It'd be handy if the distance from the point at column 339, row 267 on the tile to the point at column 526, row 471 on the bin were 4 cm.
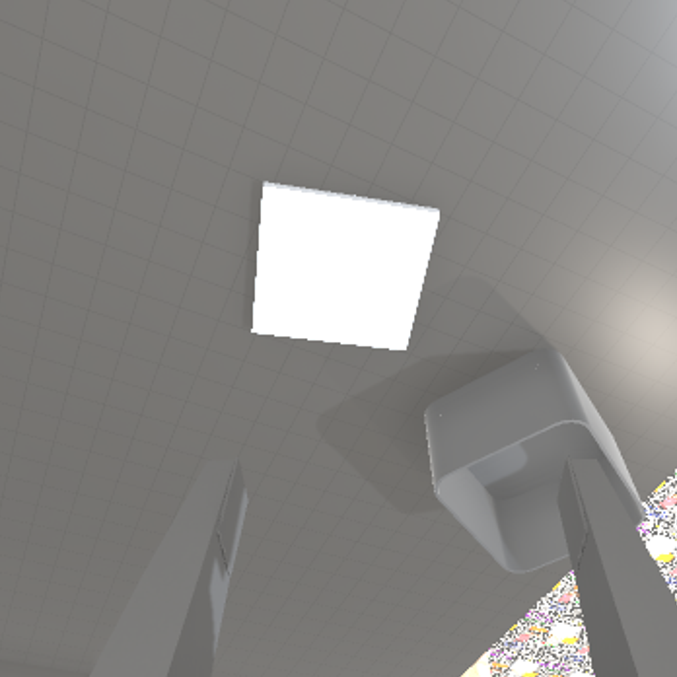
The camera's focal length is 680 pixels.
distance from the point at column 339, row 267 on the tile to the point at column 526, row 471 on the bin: 26 cm
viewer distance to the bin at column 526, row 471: 57 cm
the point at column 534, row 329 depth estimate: 49 cm
